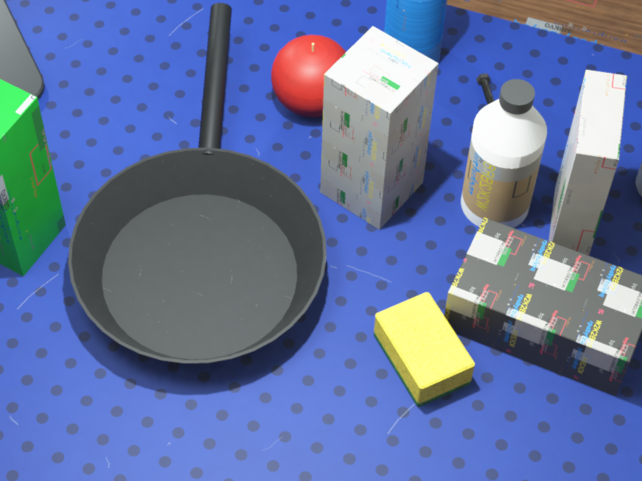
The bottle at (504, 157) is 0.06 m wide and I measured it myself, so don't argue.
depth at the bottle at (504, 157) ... 1.2 m.
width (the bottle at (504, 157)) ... 0.06 m.
